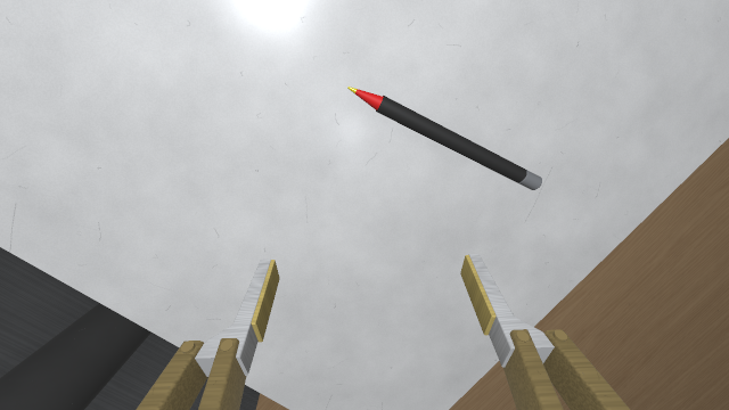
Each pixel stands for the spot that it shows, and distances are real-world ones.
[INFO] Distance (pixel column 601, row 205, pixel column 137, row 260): 311 millimeters
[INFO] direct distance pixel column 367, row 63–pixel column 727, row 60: 243 millimeters
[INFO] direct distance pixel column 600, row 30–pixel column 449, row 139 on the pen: 117 millimeters
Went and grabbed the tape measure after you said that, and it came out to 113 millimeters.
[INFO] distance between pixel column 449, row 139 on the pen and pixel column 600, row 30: 113 millimeters
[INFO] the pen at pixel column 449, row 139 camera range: 167 millimeters
